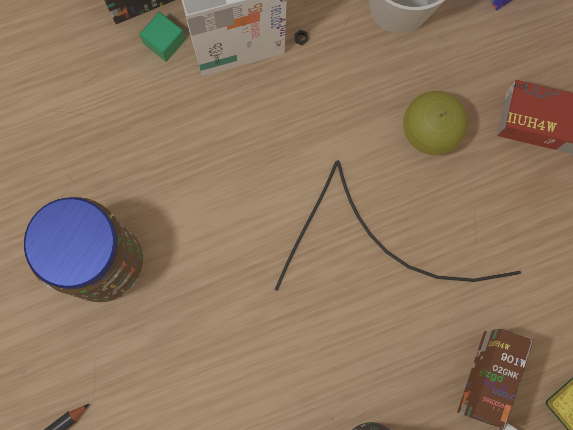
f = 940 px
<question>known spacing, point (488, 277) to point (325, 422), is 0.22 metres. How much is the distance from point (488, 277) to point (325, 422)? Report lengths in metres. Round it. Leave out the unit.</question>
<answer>0.22</answer>
